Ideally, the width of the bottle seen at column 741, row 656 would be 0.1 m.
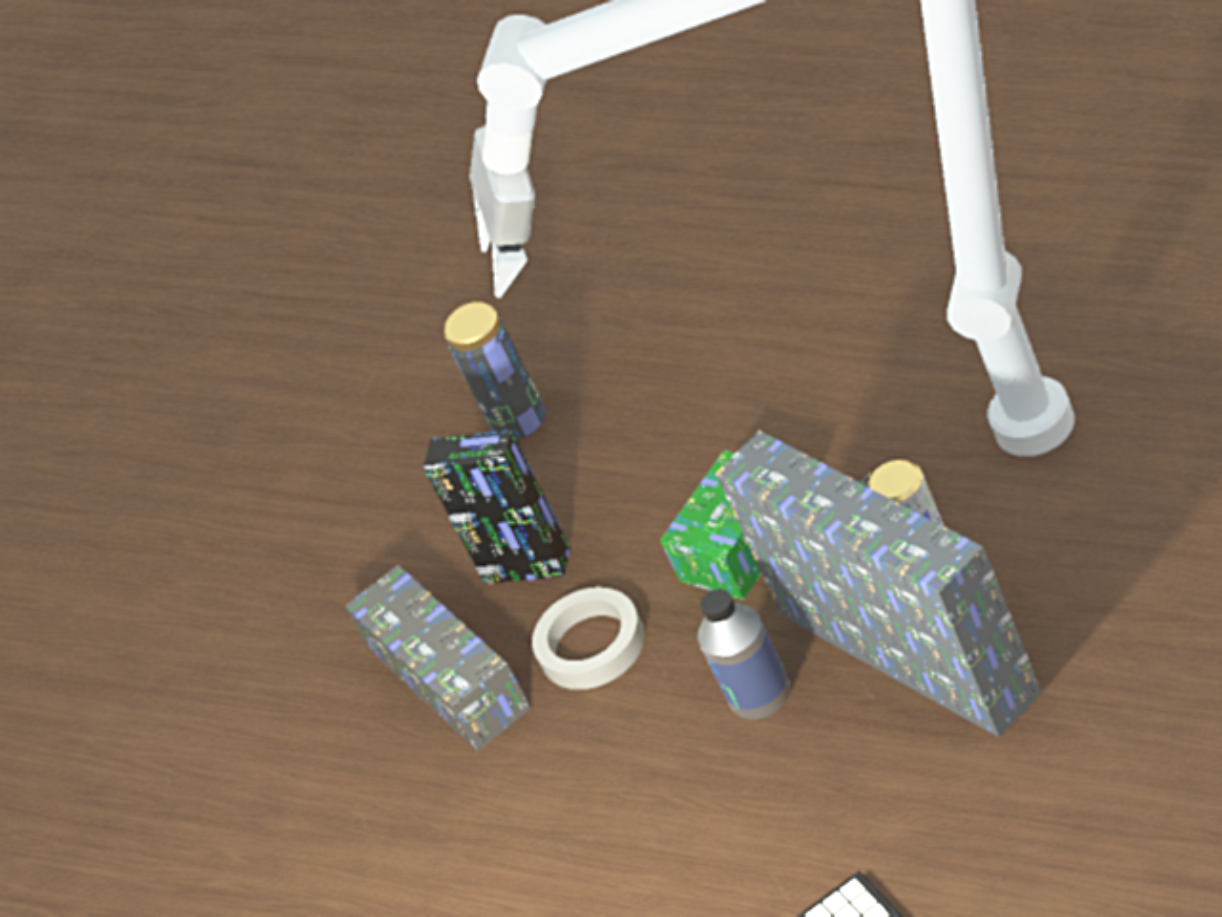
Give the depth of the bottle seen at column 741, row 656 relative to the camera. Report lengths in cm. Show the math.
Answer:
Actual size ≈ 6.0 cm
Edge pixels: (711, 667), (769, 638)
Size in pixels = √((769 − 711)² + (667 − 638)²) = 65 px
Focal length ≈ 4300 px
Distance from the camera = focal length × actual size / size in pixels = 4300 × 6.0 / 65 = 396.9 cm
